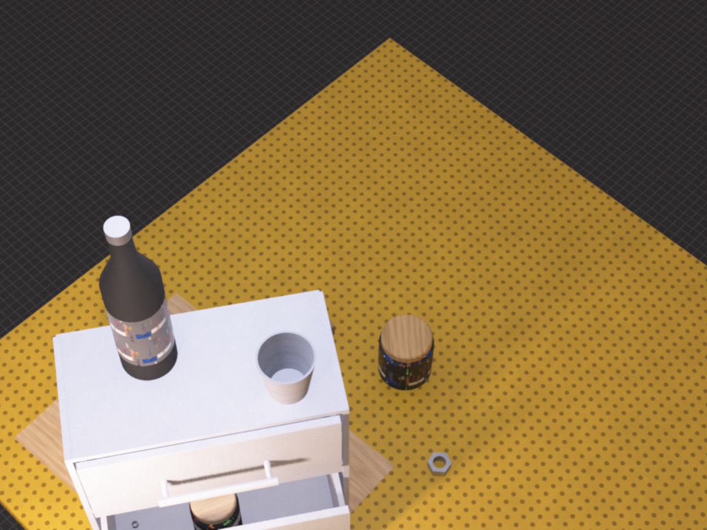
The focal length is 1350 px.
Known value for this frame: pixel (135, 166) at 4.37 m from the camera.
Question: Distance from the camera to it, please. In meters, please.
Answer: 4.37

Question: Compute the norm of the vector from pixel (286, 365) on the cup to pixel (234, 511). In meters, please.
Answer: 0.35

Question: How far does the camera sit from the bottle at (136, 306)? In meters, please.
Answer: 2.06

